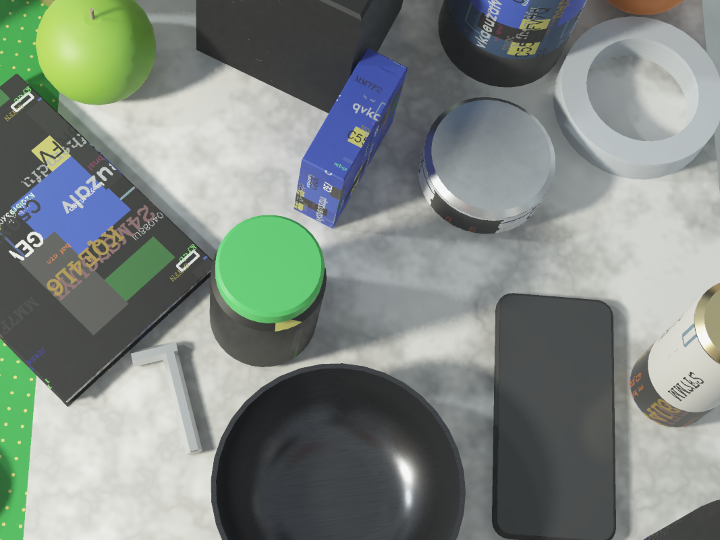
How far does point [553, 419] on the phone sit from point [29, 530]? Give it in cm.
about 32.2 centimeters

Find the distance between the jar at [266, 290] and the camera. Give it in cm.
about 80 centimeters

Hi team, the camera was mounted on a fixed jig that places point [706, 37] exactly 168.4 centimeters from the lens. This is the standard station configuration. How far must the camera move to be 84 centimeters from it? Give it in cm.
84.4 centimeters

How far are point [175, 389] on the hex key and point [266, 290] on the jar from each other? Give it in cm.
about 10.5 centimeters

